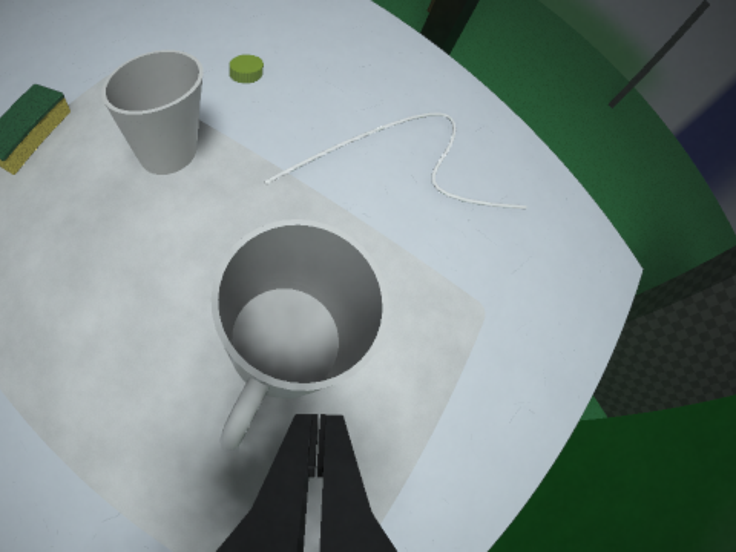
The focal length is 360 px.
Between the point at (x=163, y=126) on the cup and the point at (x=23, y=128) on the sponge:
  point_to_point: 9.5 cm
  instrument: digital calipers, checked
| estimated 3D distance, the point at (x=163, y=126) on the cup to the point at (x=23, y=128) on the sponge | 9.5 cm |
